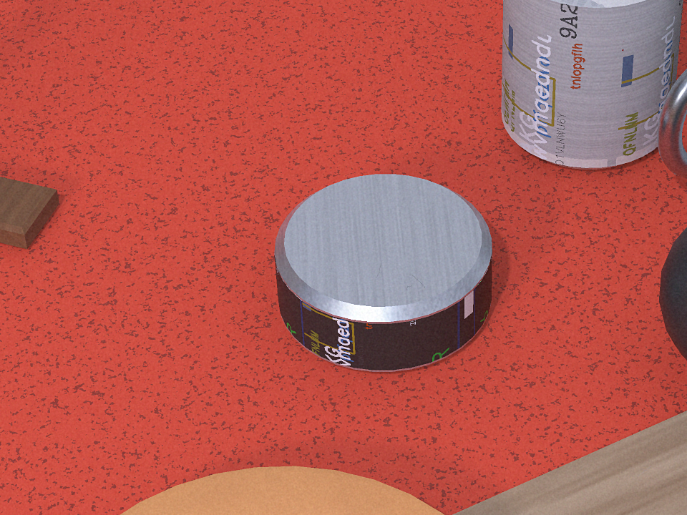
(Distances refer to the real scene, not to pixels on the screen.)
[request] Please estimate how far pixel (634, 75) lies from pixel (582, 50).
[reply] approx. 1.1 in
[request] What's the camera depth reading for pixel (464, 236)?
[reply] approx. 31.6 in
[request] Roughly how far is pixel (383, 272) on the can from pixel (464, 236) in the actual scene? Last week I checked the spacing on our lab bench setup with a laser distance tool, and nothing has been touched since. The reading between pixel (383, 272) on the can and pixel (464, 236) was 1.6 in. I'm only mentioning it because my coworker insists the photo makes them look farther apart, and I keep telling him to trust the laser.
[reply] 1.6 in
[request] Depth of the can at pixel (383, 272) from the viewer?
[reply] approx. 34.1 in
